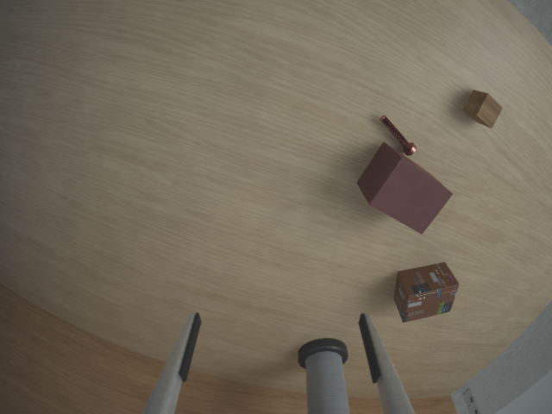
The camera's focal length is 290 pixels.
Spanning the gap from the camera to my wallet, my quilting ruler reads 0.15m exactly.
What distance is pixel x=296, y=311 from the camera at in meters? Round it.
0.42
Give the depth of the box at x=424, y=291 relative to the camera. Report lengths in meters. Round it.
0.33
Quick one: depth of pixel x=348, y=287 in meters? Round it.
0.39
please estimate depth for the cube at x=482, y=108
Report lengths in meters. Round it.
0.24
